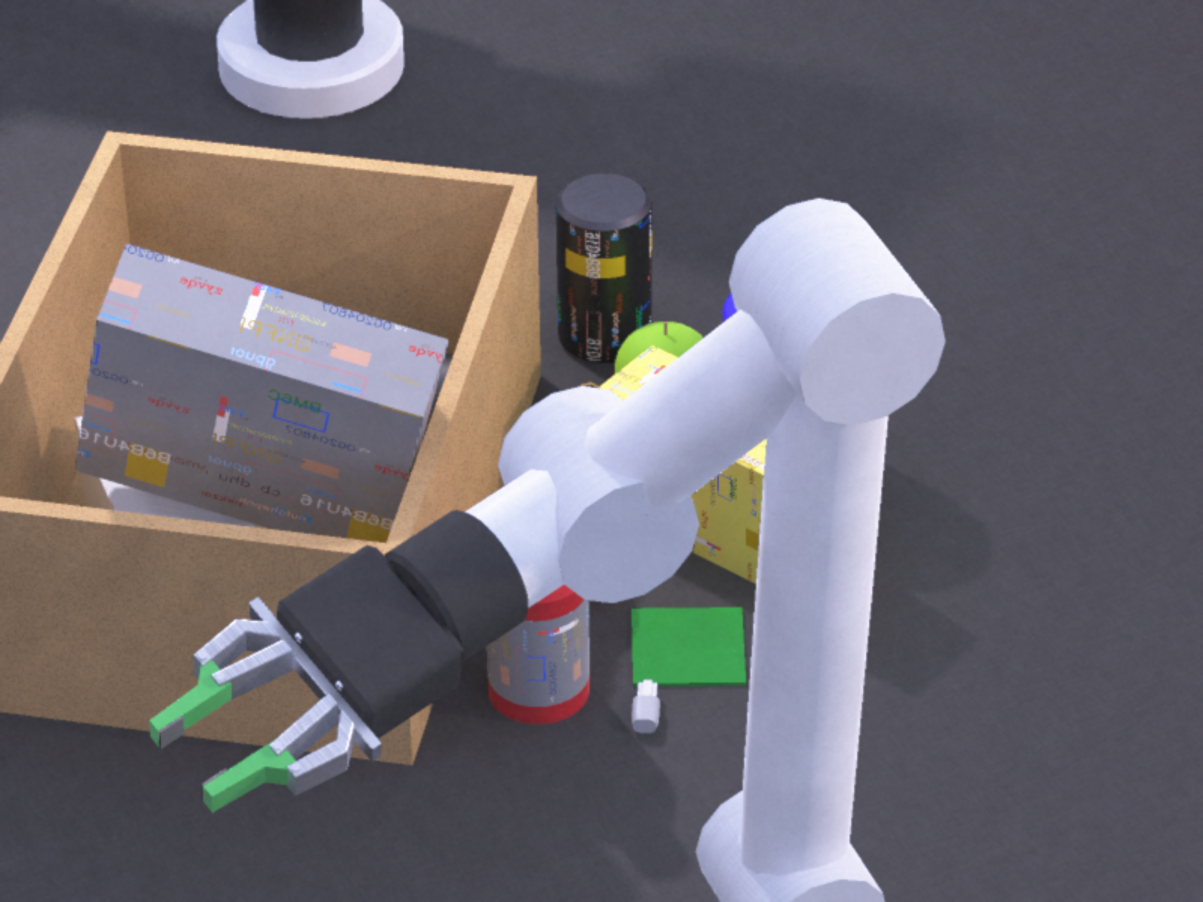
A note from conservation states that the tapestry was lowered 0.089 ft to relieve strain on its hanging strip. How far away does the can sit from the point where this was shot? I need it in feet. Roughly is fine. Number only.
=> 9
